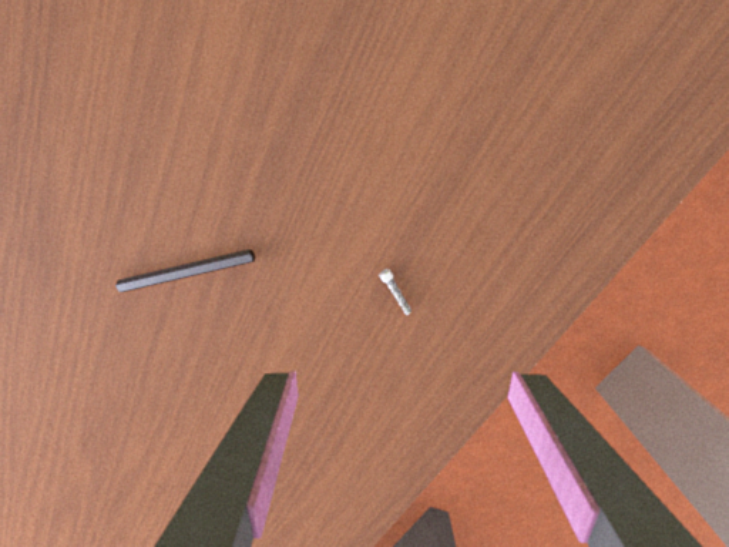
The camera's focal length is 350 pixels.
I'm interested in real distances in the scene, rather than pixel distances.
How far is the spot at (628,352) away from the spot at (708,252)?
444 millimeters
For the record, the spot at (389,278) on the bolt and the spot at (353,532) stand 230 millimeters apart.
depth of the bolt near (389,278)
178 millimeters
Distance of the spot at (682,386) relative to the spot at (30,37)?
1642 millimeters
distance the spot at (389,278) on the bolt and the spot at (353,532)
230 millimeters
